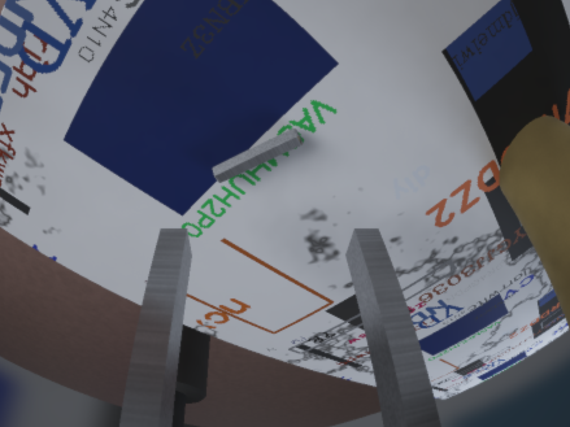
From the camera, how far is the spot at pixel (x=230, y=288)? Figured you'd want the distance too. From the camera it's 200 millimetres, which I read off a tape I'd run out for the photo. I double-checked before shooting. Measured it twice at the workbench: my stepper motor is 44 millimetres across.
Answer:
200 millimetres
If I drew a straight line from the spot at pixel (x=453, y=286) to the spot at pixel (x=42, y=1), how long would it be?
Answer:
Approx. 309 millimetres
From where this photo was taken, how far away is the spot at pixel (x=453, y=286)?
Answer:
Approx. 228 millimetres
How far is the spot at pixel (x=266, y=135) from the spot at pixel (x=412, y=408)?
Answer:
Approx. 113 millimetres
